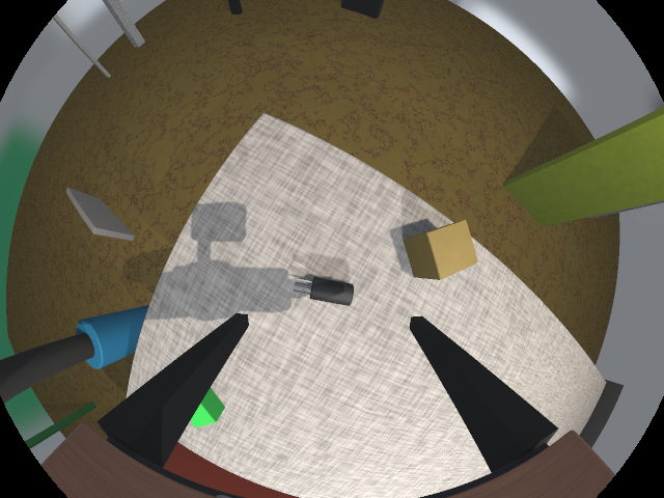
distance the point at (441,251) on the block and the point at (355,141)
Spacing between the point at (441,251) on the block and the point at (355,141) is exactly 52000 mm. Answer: That 52000 mm doesn't fit this picture. I'd estimate 1215 mm.
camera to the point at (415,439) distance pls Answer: 246 mm
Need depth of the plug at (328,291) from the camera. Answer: 223 mm
